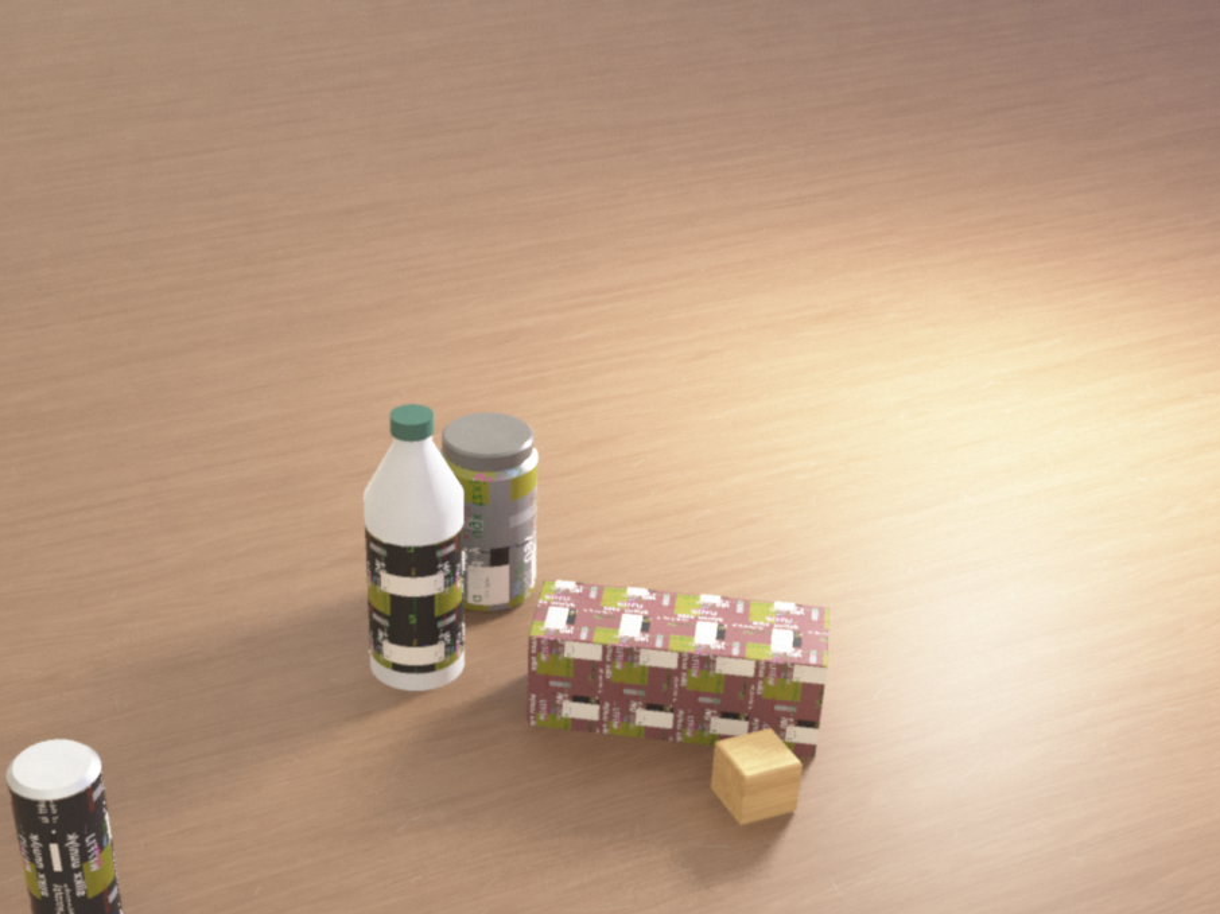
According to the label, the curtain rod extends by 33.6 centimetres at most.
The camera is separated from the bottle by 122.8 centimetres.
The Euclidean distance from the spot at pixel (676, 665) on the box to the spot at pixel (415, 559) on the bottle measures 19.3 centimetres.
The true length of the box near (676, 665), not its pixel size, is 19.9 centimetres.
